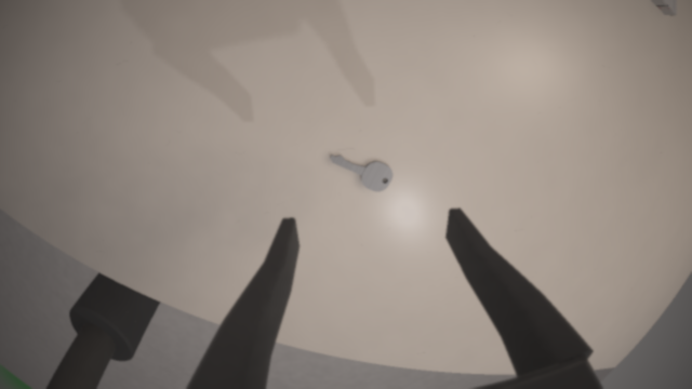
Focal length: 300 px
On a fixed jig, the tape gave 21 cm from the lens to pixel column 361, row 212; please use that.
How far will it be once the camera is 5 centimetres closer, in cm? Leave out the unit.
16
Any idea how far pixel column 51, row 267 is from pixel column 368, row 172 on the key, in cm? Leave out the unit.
188.5
